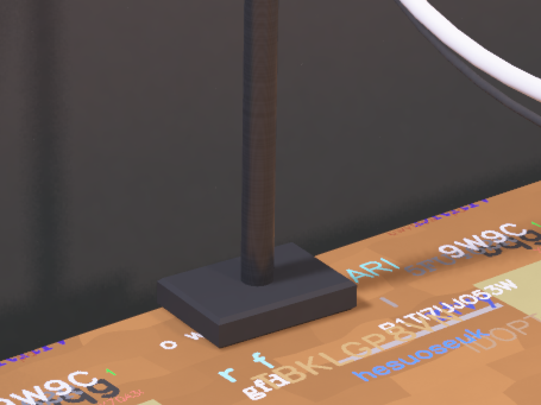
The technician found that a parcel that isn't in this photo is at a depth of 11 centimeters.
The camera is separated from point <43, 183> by 130 centimeters.
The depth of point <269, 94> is 116.8 centimeters.
